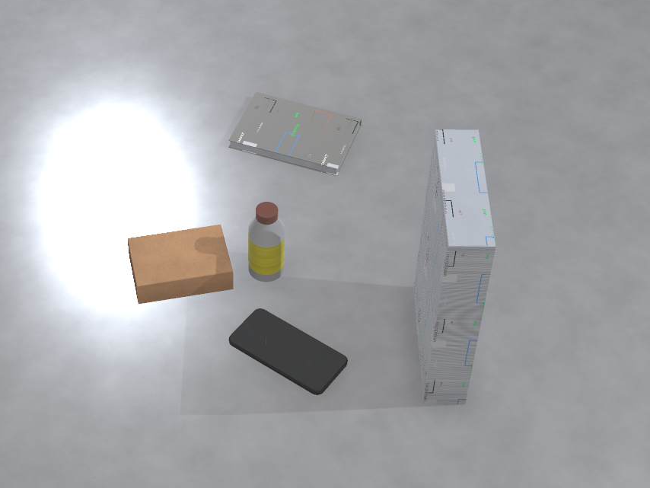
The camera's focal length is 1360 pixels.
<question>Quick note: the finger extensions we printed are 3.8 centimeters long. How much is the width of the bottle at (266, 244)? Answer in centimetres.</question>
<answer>5 centimeters</answer>
